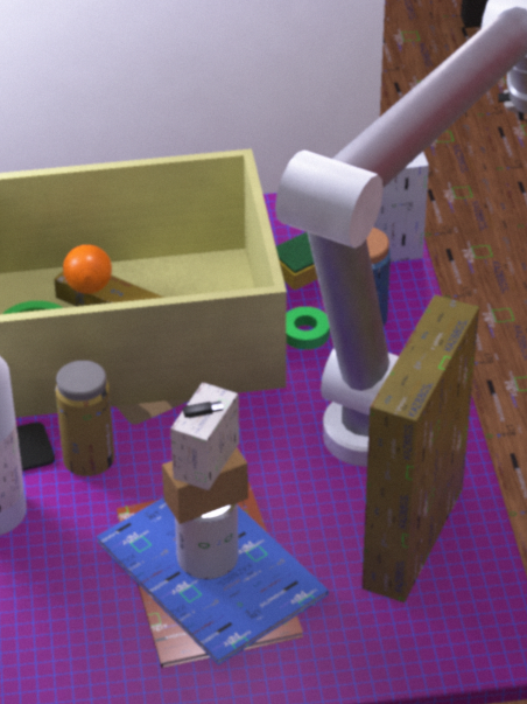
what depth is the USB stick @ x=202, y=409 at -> The depth of the USB stick @ x=202, y=409 is 2.21 m.
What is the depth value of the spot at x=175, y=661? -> The spot at x=175, y=661 is at a depth of 2.3 m.
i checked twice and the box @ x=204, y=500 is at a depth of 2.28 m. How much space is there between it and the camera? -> Relative to the camera, the box @ x=204, y=500 sits at a depth of 2.28 m.
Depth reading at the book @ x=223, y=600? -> The scene depth at the book @ x=223, y=600 is 2.35 m.
